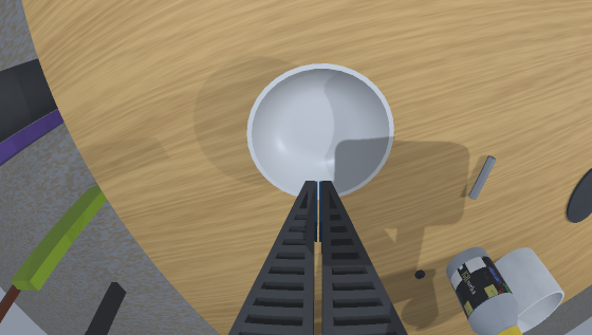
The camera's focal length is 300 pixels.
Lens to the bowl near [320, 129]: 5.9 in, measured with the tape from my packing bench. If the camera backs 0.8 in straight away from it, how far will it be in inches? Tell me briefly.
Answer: That comes to 6.7 in.
